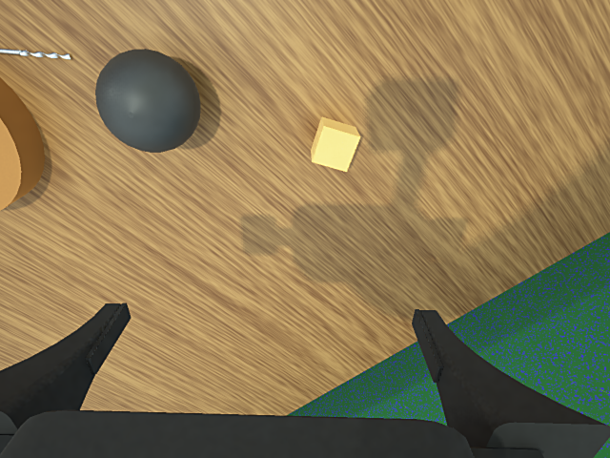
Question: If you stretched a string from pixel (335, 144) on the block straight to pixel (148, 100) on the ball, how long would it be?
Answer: 106 millimeters

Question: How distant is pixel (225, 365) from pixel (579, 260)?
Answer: 413 millimeters

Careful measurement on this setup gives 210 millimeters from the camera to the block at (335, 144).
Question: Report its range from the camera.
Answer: 210 millimeters

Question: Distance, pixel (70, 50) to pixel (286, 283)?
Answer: 221 millimeters

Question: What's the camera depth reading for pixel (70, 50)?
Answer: 200 millimeters

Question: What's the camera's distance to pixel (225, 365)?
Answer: 357 millimeters

